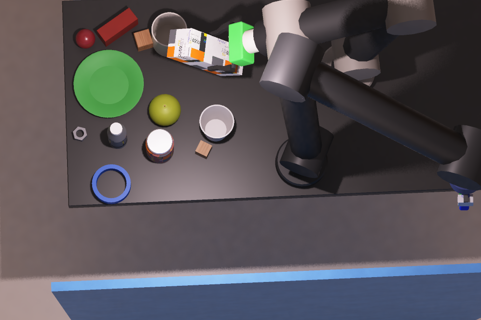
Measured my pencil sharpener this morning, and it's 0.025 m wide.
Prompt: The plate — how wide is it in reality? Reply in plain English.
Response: The plate has a width of 0.18 m.

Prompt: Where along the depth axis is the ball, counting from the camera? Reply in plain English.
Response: Seen from the camera, the ball lies at a depth of 3.67 m.

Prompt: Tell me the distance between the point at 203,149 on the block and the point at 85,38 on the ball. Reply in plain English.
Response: Measured in 3D, the distance from the point at 203,149 on the block to the point at 85,38 on the ball is 0.41 m.

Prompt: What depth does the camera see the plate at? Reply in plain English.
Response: Seen from the camera, the plate lies at a depth of 3.69 m.

